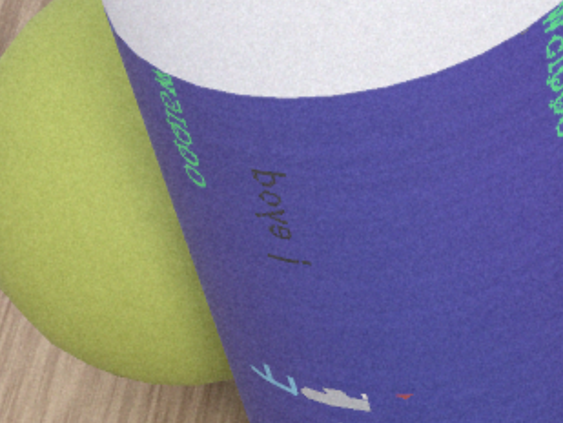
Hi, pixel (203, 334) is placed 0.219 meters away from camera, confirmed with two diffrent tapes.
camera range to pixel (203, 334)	0.219 meters
